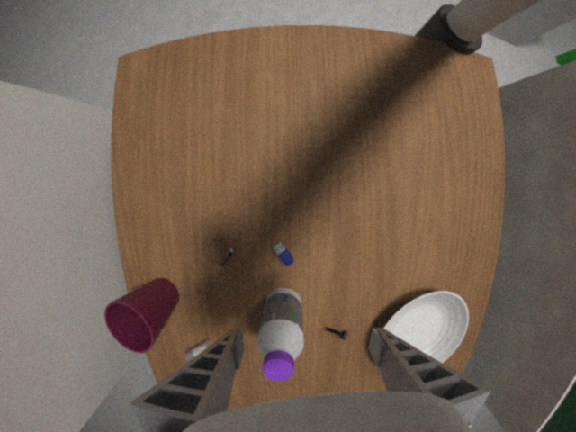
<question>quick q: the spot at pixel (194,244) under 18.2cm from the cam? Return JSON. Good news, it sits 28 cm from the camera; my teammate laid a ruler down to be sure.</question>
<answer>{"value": false}</answer>
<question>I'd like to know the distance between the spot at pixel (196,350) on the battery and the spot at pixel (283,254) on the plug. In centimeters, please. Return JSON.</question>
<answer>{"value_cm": 17.9}</answer>
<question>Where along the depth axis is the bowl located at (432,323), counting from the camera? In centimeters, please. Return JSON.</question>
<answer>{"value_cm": 28.7}</answer>
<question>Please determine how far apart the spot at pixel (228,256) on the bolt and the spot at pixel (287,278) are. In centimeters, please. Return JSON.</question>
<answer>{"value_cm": 7.2}</answer>
